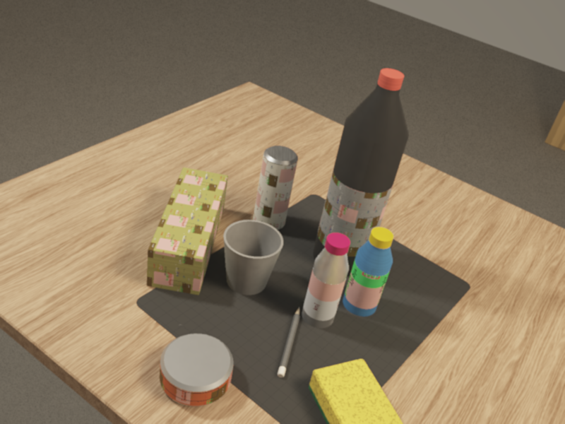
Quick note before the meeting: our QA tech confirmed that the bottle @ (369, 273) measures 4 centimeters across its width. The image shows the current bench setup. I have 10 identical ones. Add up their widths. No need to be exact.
That would be 40 centimeters.
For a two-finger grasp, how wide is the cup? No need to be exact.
6 centimeters wide.
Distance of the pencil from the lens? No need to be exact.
Depth: 65 centimeters.
